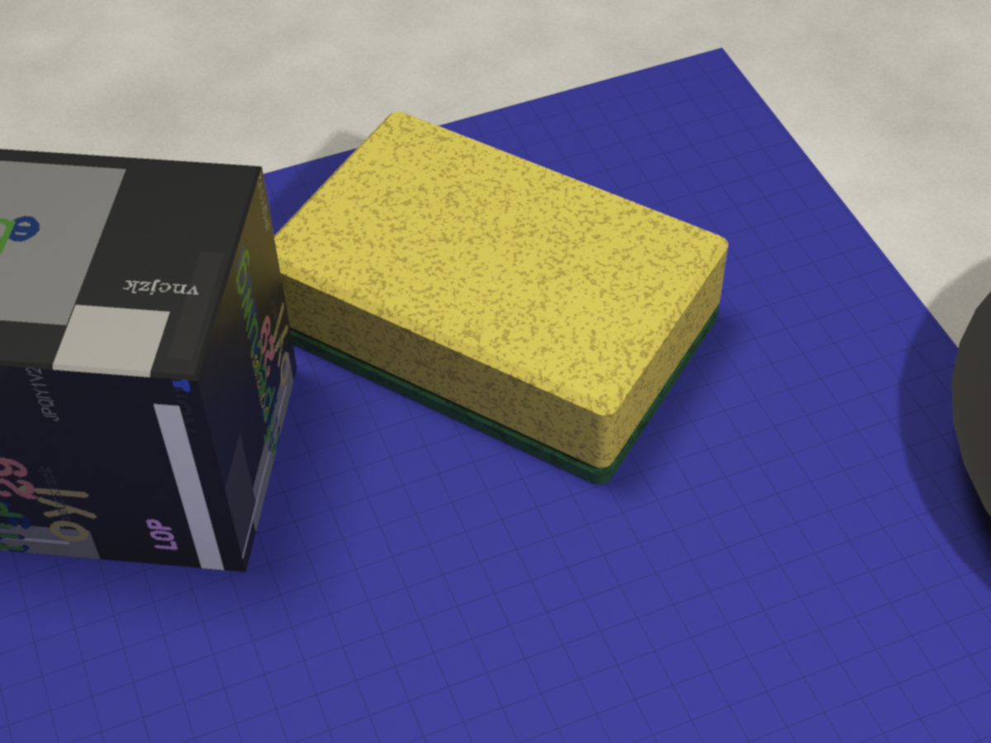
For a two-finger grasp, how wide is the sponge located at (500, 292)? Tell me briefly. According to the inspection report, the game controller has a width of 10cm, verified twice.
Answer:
Looks like 7cm.
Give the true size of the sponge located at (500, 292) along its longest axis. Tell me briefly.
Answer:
close to 11cm
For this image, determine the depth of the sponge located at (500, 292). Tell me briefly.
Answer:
The sponge located at (500, 292) sits about 38cm away.
